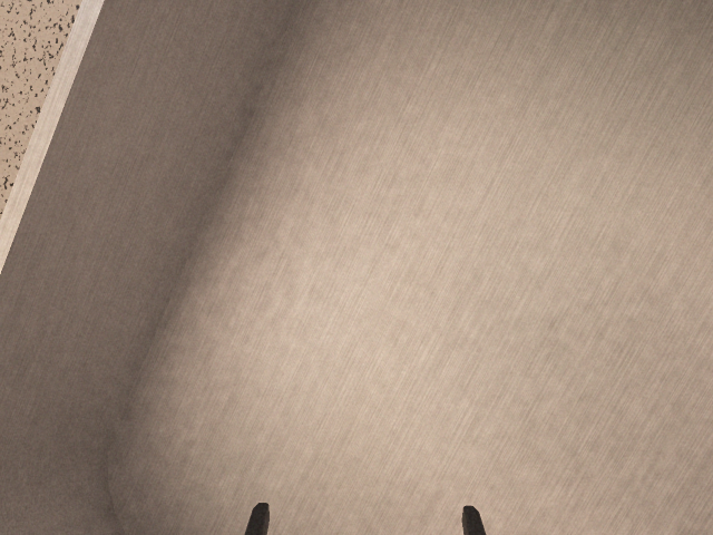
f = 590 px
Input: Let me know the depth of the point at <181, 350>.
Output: 200mm
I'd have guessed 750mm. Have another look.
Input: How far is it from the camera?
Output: 200mm
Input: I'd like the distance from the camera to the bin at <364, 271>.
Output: 177mm
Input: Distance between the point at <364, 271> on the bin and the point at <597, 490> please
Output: 86mm
